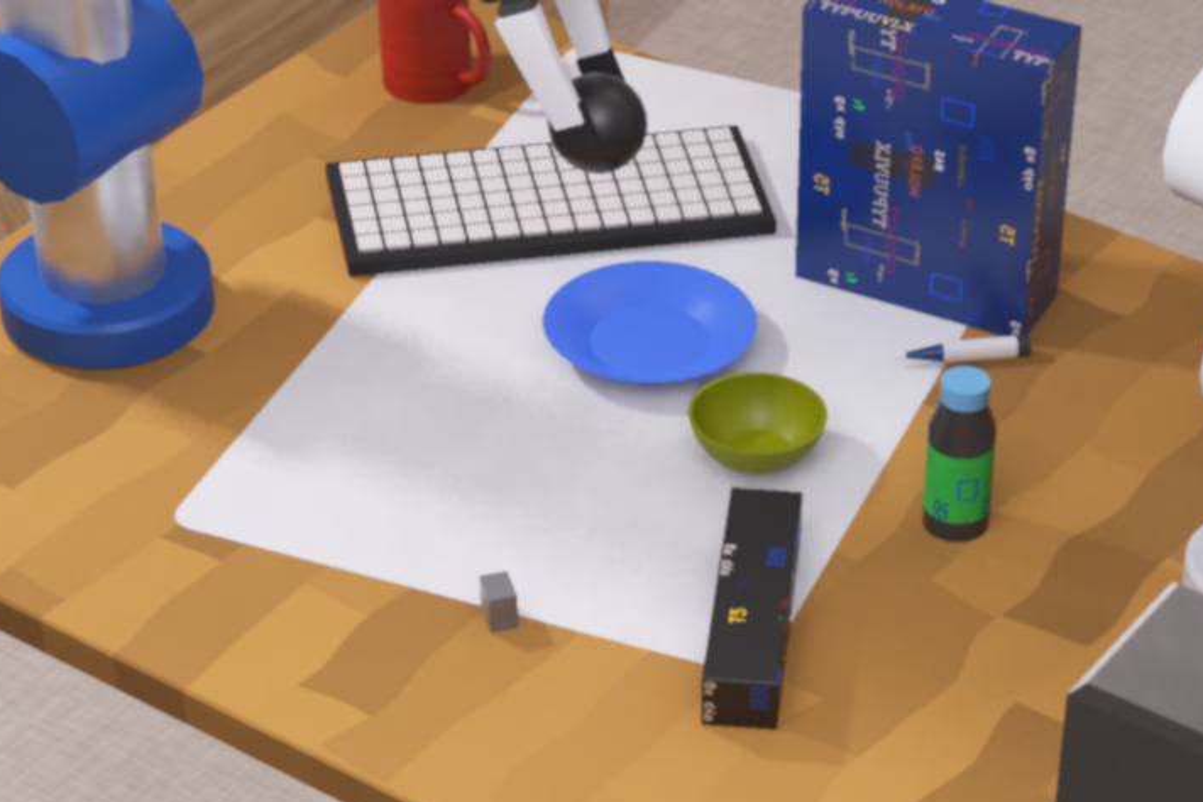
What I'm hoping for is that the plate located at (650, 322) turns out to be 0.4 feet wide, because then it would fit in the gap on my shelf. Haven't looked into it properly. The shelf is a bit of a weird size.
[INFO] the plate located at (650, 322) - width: 0.5 feet.
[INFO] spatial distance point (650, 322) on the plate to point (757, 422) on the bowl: 0.4 feet.
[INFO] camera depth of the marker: 7.2 feet.
